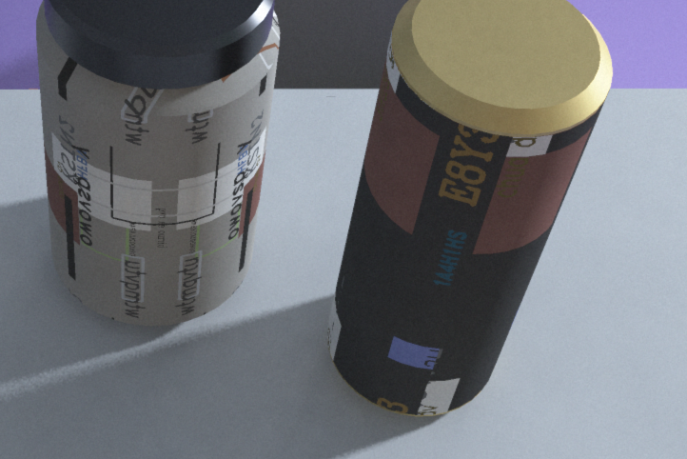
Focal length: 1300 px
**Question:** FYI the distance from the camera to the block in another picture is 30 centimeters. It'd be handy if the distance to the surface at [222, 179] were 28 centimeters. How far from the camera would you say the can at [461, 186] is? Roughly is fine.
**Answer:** 31 centimeters

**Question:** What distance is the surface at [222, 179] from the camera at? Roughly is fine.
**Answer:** 35 centimeters

